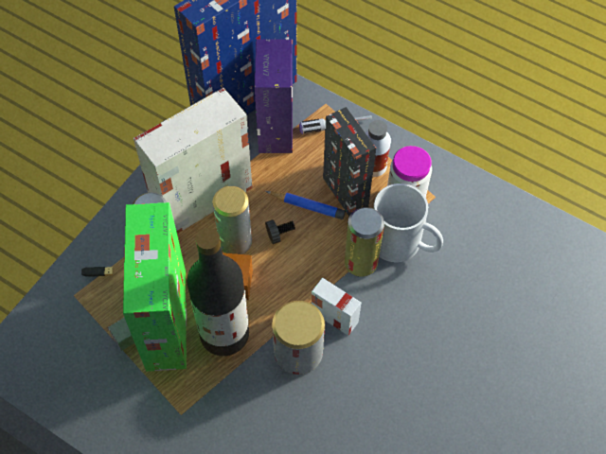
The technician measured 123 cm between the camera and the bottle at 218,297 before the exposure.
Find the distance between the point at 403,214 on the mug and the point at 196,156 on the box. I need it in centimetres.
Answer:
It comes to 36 cm.
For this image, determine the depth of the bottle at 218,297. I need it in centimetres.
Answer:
The depth is 123 cm.
